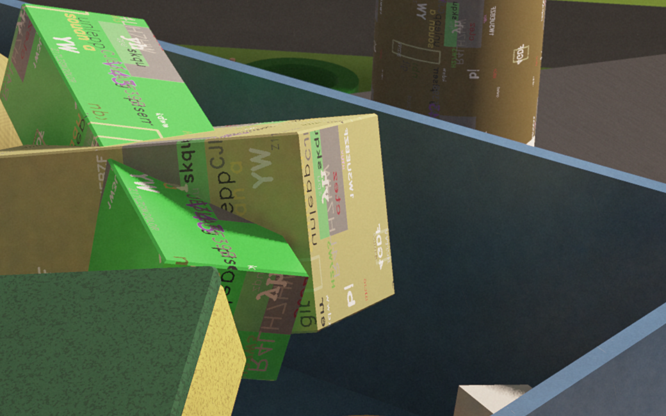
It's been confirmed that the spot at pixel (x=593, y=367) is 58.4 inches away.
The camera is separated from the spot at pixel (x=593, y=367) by 58.4 inches.
